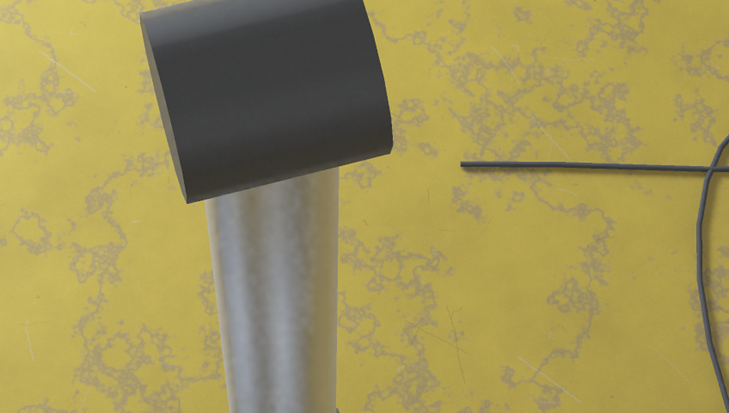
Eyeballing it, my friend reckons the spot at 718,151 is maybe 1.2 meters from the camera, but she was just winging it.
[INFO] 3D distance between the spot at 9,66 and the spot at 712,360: 0.46 meters
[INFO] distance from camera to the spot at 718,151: 1.593 meters
